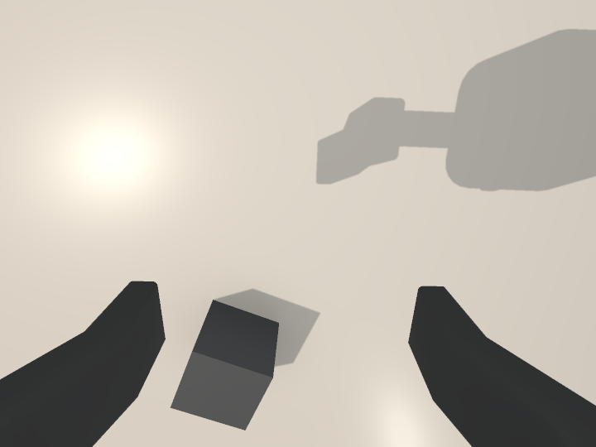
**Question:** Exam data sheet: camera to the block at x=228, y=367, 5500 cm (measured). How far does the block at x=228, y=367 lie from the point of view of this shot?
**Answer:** It looks closer to 18.9 cm, so I'd double-check that 5500 cm.

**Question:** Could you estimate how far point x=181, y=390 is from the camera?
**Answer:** 19.6 cm.

